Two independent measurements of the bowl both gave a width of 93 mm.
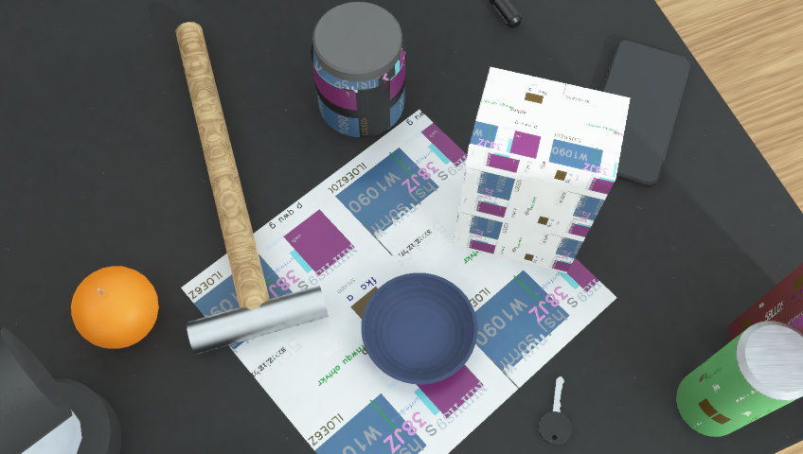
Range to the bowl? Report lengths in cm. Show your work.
True size ≈ 9.3 cm, as given
Edge pixels: (361, 328), (476, 328)
Size in the image = 476 - 361 = 115 px
Focal length ≈ 810 px
Depth = focal length * true size / size in the image = 810 * 9.3 / 115 = 65.5 cm
